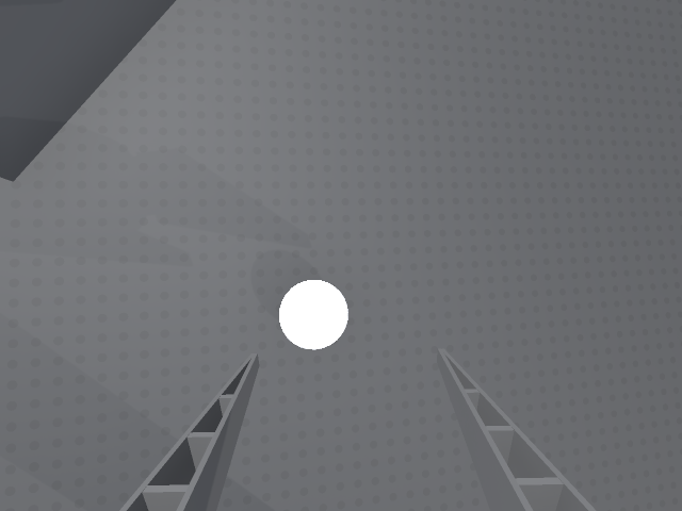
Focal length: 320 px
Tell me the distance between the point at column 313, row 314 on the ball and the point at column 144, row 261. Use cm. They're about 11.1 centimetres apart.
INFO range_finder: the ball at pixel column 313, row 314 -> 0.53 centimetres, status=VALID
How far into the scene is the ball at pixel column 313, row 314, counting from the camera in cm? Roughly 16.9 centimetres. The 0.53 centimetres figure must have the wrong number or unit.
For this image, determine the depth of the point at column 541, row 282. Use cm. The point at column 541, row 282 sits about 23.5 centimetres away.
